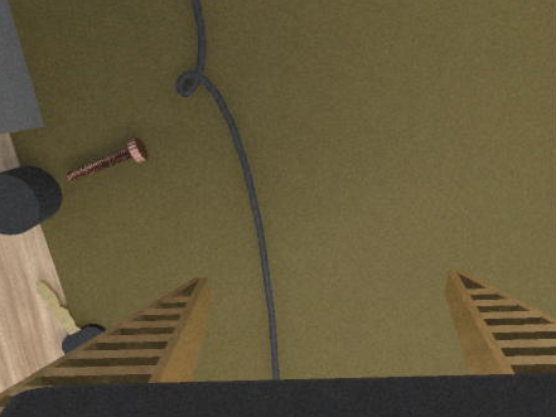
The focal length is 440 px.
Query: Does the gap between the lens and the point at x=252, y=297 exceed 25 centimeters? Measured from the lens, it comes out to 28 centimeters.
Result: yes
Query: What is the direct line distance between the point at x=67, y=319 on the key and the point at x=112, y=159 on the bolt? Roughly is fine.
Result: I get 11 centimeters.
